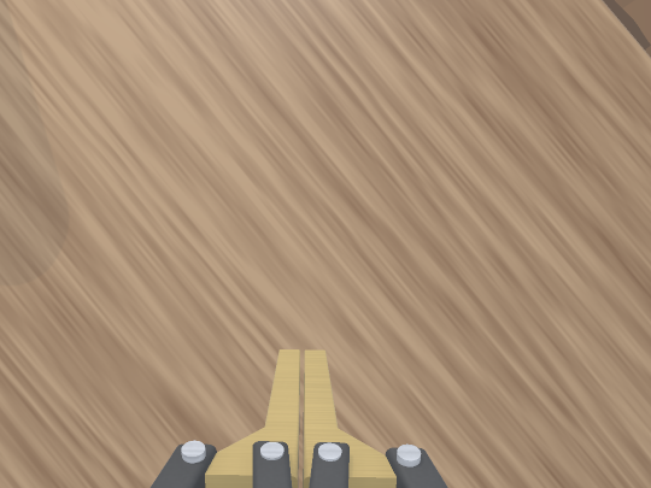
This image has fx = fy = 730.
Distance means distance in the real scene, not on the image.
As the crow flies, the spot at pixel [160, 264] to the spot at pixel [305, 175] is 3.7 inches.
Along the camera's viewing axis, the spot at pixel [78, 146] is 15.8 inches out.
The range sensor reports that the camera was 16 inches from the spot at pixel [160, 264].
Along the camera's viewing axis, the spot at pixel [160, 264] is 16 inches out.
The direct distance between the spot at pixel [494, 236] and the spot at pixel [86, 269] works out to 9.2 inches.
